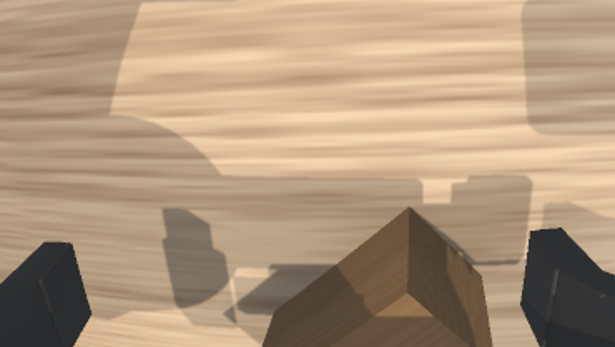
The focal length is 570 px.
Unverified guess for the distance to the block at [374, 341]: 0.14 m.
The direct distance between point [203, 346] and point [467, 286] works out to 0.086 m.
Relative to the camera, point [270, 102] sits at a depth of 0.136 m.
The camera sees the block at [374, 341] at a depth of 0.115 m.
